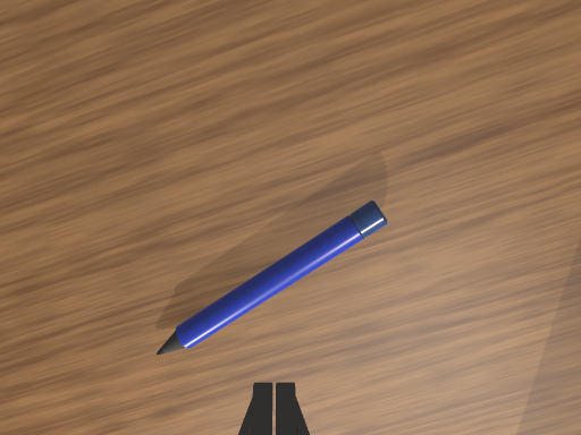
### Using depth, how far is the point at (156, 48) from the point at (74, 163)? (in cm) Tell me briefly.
Just about 6.9 cm.

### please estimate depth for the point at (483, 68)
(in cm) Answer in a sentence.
It's about 22.4 cm away.

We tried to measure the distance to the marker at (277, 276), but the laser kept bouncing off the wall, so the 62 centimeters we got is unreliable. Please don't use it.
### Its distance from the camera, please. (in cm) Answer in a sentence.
It's 24.6 cm away.

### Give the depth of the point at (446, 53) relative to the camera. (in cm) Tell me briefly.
22.2 cm or so.

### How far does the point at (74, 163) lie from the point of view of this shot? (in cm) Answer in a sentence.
It's 23.7 cm away.

